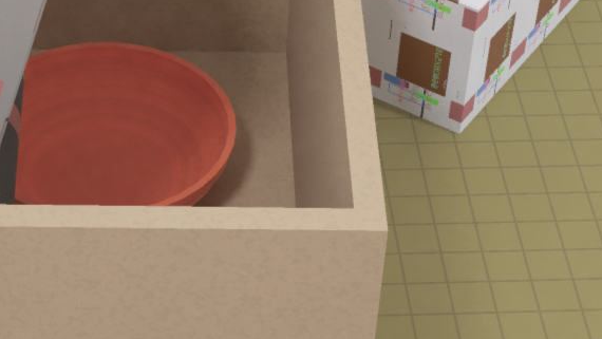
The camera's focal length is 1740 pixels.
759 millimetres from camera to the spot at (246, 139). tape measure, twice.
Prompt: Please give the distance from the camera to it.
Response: 759 millimetres.

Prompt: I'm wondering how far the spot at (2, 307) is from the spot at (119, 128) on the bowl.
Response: 264 millimetres.

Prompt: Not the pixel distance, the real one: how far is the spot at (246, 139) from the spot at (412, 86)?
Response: 78 millimetres.

